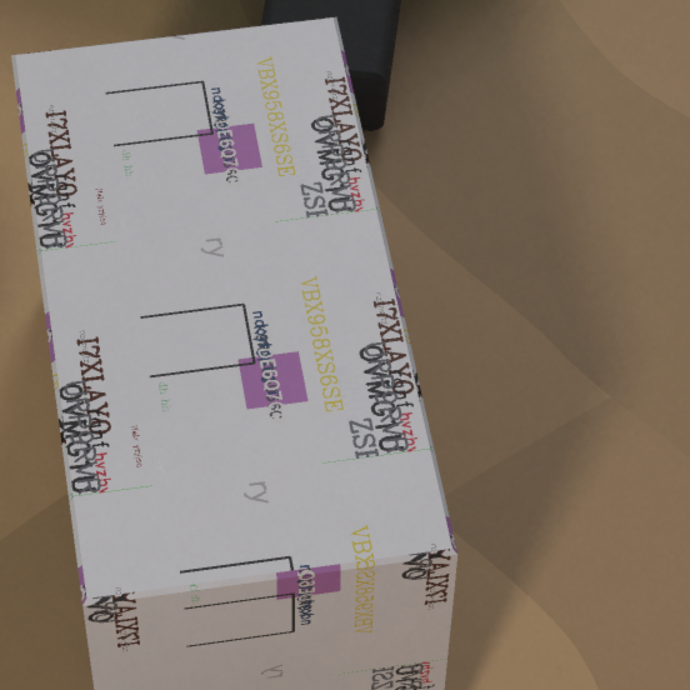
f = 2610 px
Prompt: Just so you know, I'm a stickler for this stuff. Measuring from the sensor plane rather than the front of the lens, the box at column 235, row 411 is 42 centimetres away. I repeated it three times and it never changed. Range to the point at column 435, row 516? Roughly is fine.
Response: The depth is 41 centimetres.

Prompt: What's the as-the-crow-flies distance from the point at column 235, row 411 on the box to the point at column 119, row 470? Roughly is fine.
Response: I get 2 centimetres.

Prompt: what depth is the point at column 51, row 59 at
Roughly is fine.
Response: The camera is 46 centimetres from the point at column 51, row 59.

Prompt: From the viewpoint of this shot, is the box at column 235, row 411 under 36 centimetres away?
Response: Nope

